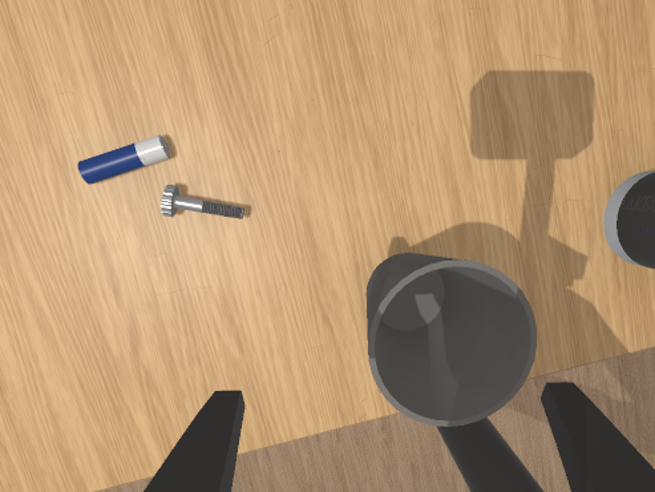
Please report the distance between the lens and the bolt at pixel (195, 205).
310 mm

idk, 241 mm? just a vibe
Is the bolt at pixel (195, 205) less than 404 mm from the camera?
yes

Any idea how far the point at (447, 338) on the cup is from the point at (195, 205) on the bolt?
173 mm

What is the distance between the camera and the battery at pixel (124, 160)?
305 mm

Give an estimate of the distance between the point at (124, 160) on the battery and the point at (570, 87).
283 mm

